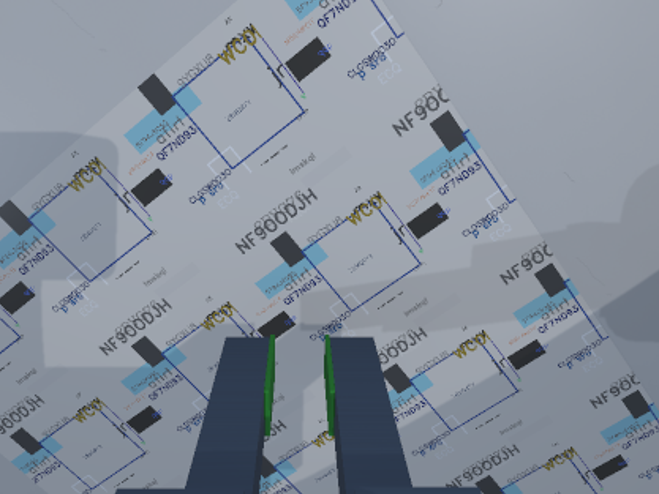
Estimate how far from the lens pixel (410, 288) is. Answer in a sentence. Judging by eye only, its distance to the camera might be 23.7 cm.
The camera is separated from pixel (410, 288) by 18.7 cm.
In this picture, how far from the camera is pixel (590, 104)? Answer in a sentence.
Pixel (590, 104) sits 16.8 cm from the camera.
